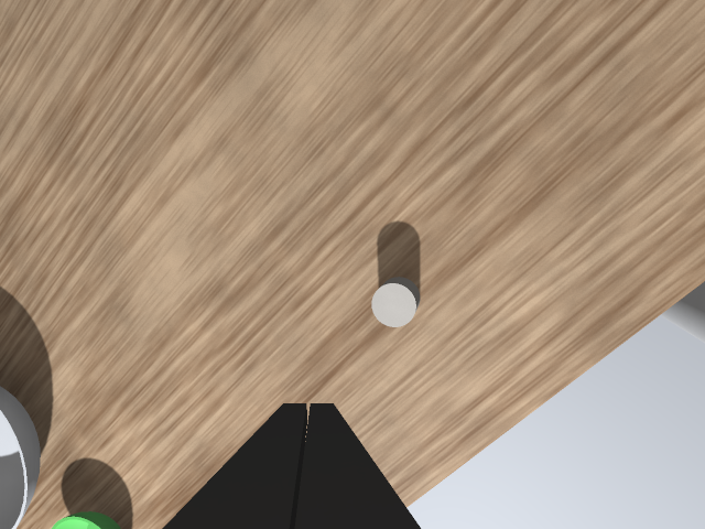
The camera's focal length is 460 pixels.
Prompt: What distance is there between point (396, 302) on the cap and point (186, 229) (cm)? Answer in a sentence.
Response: That's roughly 18.7 cm.

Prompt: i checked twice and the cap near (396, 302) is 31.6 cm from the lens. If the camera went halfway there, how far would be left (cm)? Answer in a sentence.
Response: Going by the figure you gave, it's 15.8 cm.

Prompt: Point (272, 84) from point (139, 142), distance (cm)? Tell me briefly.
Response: Straight line: 12.6 cm.

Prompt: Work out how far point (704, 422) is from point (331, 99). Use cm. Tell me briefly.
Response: Straight line: 128 cm.

